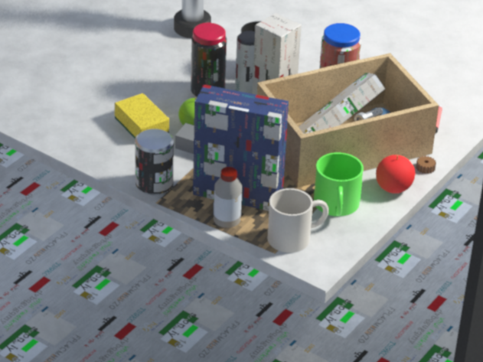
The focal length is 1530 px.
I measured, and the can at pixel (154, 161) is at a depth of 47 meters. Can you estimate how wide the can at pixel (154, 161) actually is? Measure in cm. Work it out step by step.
47 meters can't be right, so I'll go by the picture.
Depth: about 292.8 cm
Edges: (135, 161), (173, 161)
Apparent span = 173 - 135 = 38 px
Real span = depth * apparent span / focal length = 292.8 * 38 / 1530 = 7.3 cm
